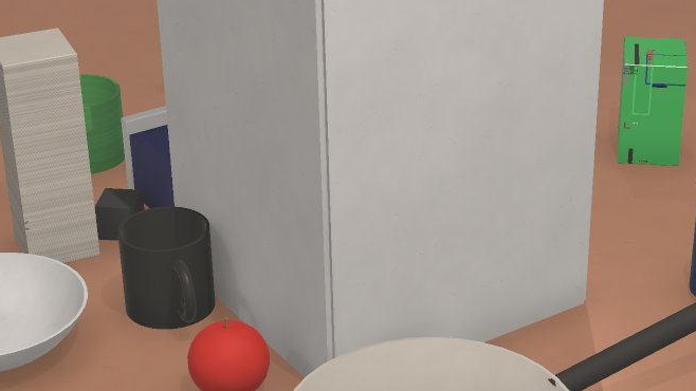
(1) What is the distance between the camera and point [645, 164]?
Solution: Around 5.8 ft
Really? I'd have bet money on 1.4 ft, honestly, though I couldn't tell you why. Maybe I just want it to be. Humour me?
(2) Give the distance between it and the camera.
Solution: Around 5.8 ft
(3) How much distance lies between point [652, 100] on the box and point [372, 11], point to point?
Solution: Around 1.9 ft
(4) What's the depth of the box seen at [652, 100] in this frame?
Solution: Around 5.7 ft
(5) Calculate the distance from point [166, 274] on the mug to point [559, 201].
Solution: Around 1.2 ft
